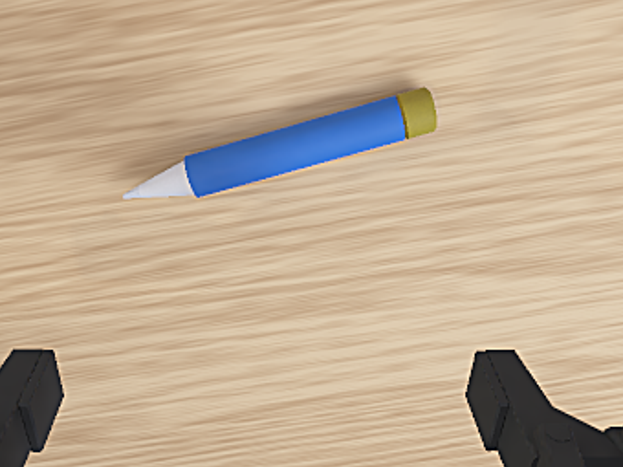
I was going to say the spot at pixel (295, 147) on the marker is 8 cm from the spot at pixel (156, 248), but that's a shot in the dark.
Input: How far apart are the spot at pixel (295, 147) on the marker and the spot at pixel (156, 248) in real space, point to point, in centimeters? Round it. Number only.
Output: 7
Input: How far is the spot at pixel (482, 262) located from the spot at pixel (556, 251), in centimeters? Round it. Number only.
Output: 3
